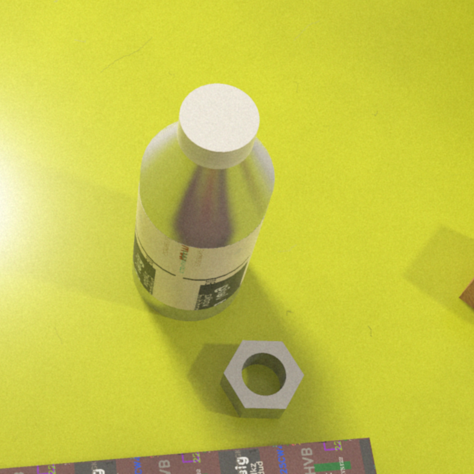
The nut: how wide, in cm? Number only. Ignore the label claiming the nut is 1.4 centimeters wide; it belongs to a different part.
3.2

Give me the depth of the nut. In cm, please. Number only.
47.1

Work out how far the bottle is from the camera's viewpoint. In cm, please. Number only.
39.4

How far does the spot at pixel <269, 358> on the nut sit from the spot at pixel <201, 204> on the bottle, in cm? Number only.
11.1

